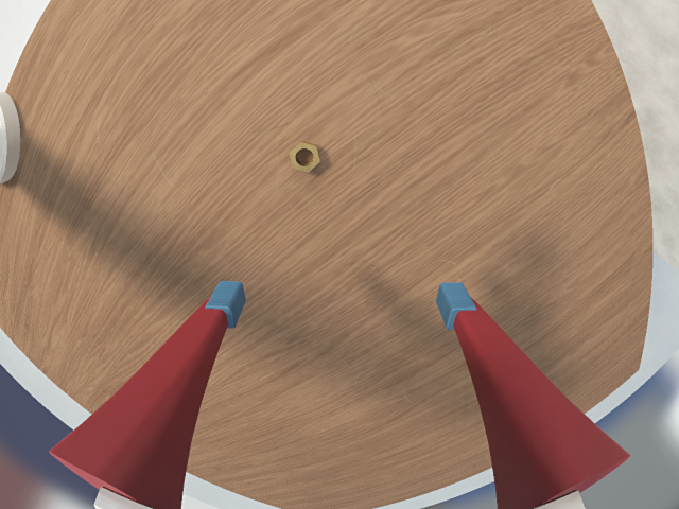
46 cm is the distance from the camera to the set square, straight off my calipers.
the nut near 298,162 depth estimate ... 17 cm
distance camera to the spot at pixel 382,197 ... 18 cm
